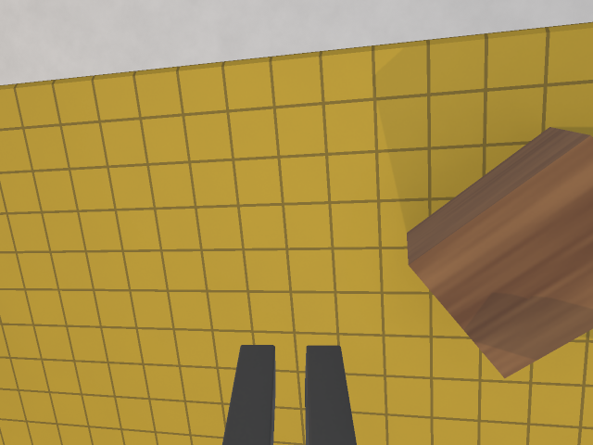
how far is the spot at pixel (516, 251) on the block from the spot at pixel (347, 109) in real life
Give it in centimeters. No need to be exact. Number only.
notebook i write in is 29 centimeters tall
8
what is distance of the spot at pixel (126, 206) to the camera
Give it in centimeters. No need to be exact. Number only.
20
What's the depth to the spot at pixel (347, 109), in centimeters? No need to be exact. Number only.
17
